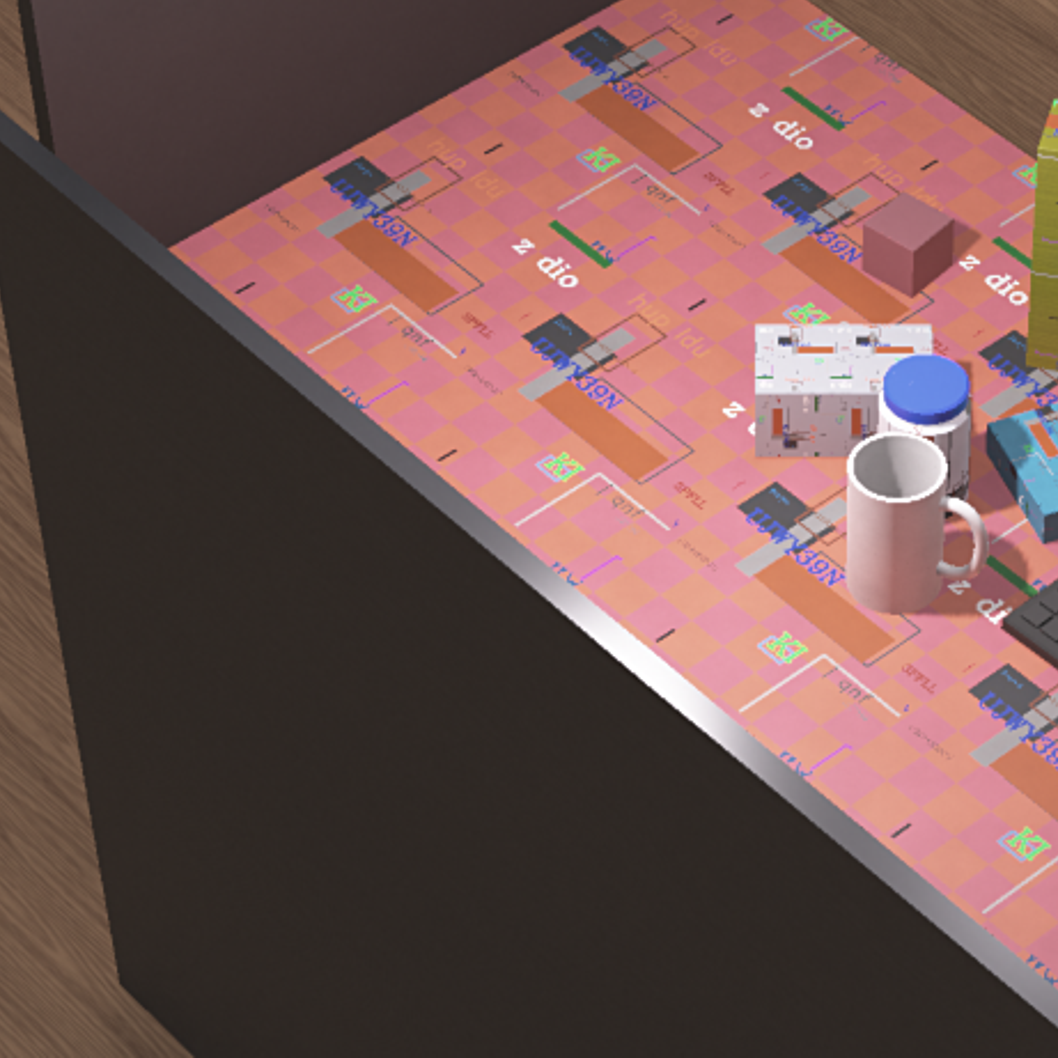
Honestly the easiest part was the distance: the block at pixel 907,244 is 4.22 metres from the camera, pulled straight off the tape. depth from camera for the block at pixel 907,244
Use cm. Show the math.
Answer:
Distance ≈ 422.0 cm (from the question)
There's nothing to calculate: the depth is 422.0 cm.
